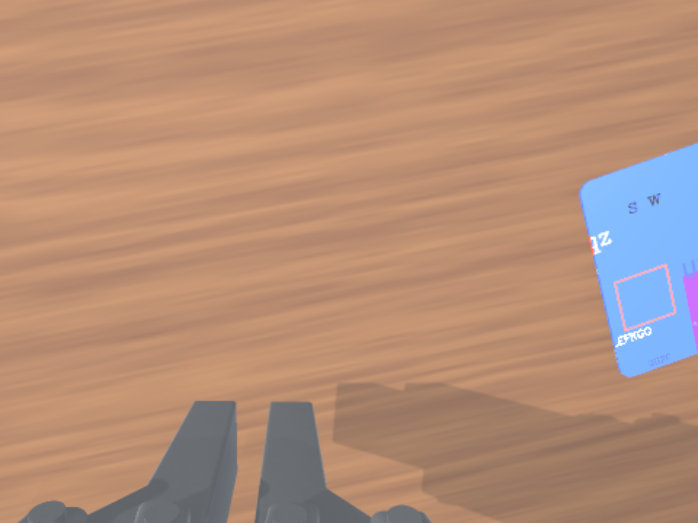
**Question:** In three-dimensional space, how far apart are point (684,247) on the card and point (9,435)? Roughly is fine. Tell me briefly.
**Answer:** I get 7 in.

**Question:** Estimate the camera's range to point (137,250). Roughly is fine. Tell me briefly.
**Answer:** That's 5 in.

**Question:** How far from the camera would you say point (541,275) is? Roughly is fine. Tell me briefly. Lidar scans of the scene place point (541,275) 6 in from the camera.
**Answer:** Using the given value, 6 in.

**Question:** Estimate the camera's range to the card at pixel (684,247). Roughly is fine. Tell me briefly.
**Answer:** That's 6 in.

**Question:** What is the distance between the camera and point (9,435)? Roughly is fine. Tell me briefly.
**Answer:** The camera is 5 in from point (9,435).

